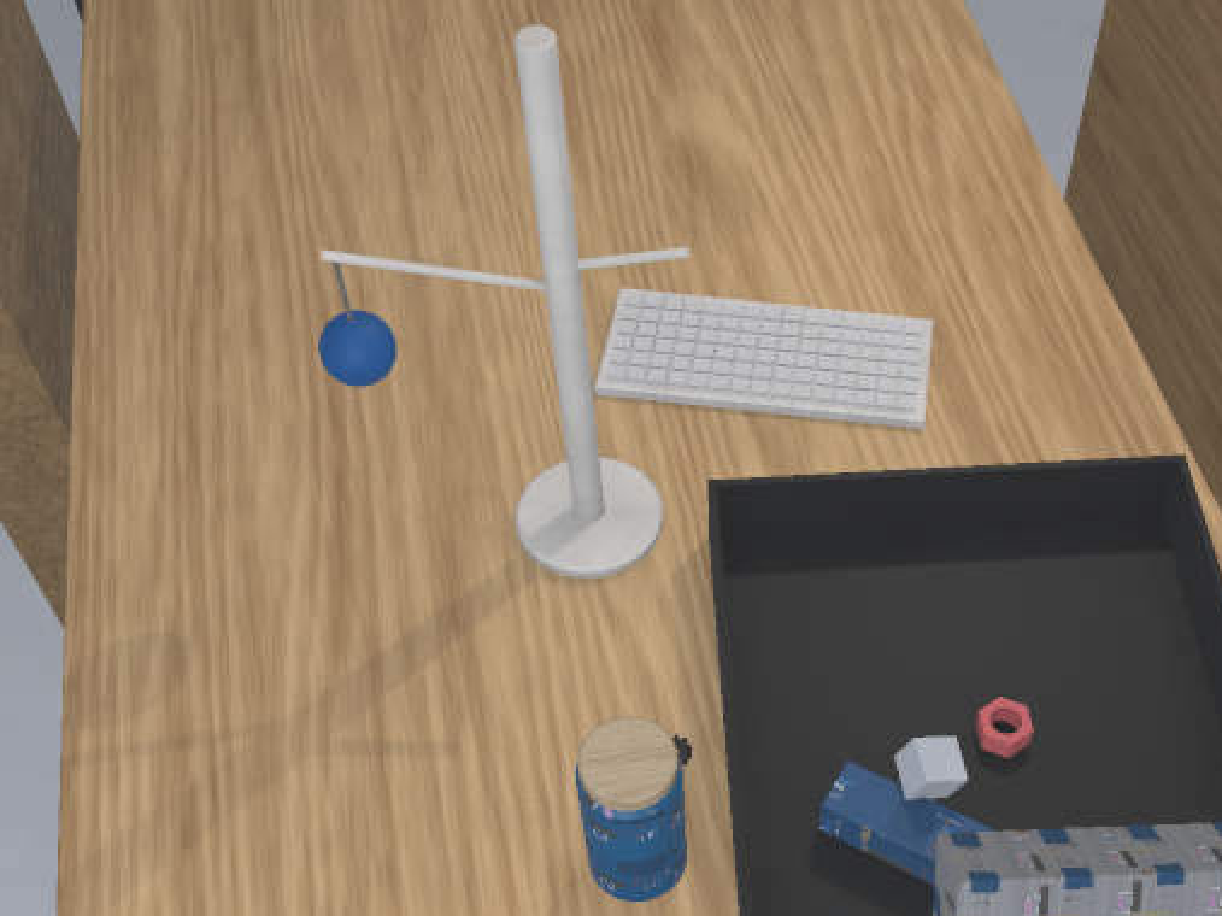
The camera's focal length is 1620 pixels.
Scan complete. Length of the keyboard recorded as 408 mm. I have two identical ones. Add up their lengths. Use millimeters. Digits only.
816
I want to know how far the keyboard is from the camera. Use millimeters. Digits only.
2054
